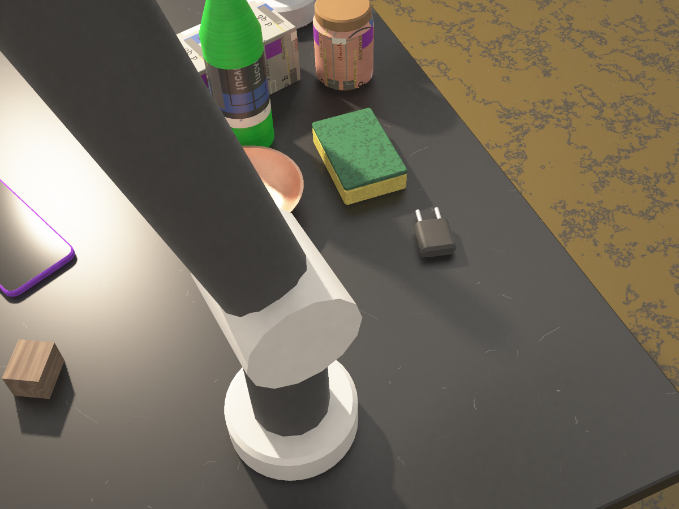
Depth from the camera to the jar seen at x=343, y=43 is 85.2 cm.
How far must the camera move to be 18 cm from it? 67.2 cm
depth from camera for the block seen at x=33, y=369 65.2 cm
